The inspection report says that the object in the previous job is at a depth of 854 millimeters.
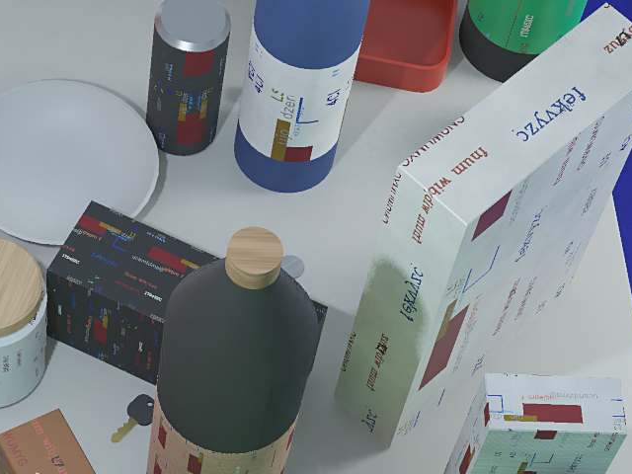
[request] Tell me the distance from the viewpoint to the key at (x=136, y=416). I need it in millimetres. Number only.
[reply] 1321
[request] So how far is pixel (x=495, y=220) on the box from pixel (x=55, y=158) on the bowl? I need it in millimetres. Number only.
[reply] 417
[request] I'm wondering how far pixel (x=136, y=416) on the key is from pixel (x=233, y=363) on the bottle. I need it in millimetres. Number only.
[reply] 266
